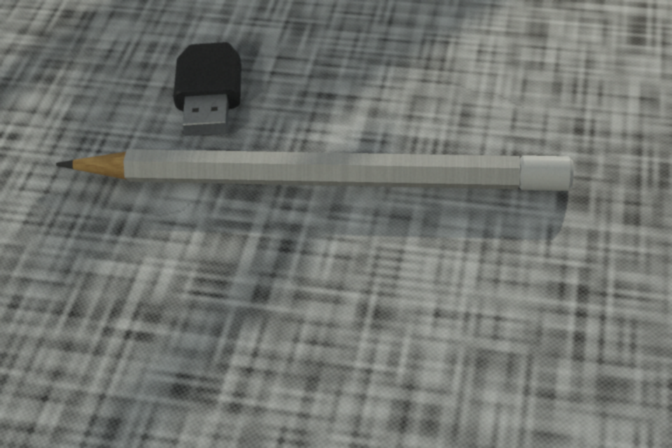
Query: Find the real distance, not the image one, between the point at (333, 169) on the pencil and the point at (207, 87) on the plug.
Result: about 49 mm
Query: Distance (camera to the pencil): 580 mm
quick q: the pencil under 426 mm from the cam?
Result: no
